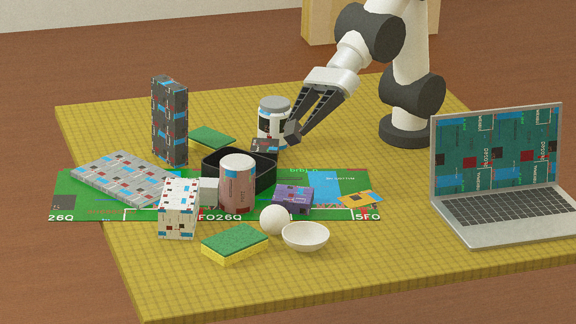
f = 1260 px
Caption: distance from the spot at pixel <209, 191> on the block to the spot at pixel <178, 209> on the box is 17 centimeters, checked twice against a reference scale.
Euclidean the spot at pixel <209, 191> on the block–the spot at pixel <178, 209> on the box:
17 centimeters
